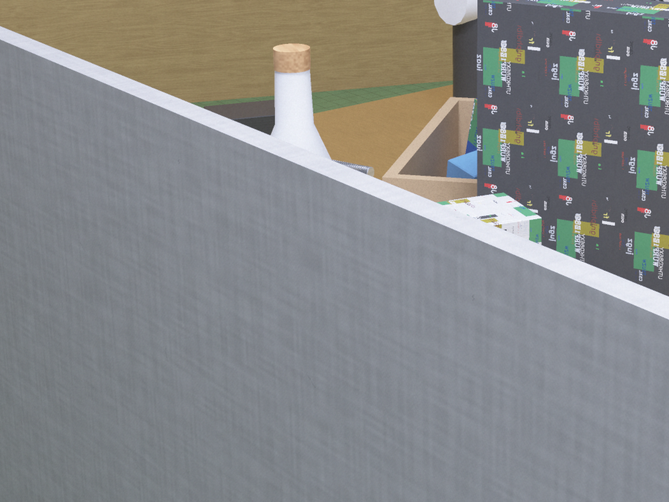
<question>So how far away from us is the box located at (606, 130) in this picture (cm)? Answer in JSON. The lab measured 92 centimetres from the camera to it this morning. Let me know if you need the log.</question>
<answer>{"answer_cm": 92}</answer>
